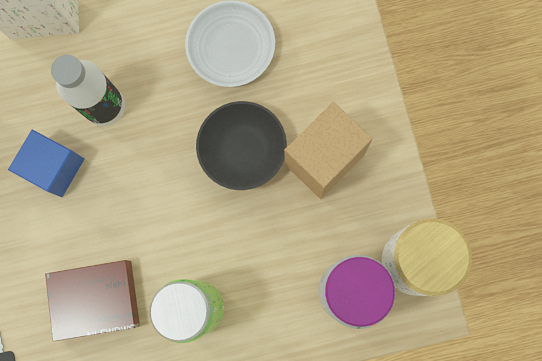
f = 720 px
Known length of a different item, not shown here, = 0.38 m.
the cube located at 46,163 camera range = 0.77 m
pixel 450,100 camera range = 1.617 m
